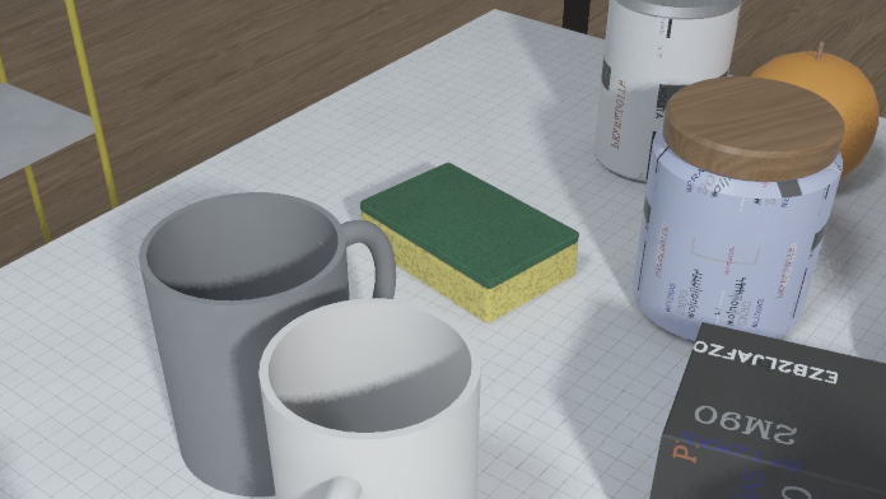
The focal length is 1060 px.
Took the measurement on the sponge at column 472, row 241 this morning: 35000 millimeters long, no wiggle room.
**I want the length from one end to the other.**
It looks closer to 112 millimeters, so I'd double-check that 35000 millimeters.

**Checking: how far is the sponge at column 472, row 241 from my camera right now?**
556 millimeters.

